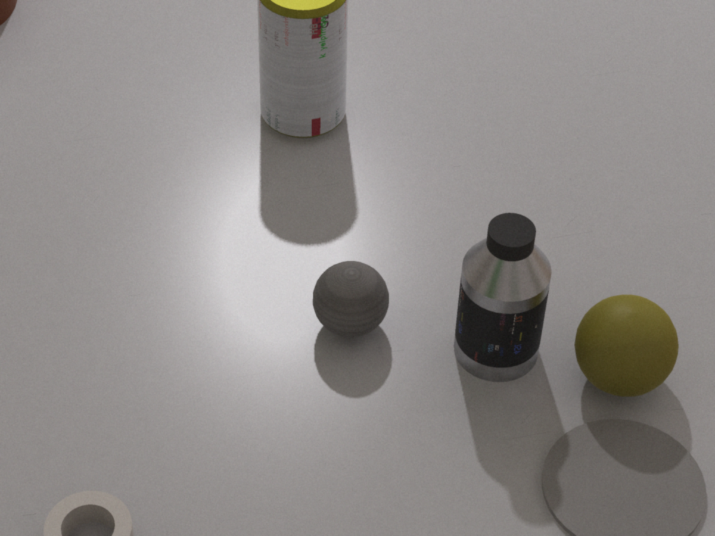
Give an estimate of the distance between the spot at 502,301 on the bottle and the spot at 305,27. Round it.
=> 0.27 m
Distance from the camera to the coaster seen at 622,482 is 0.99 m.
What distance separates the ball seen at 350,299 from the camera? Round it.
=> 1.03 m
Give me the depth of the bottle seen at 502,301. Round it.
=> 0.99 m
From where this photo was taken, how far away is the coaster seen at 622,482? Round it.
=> 0.99 m
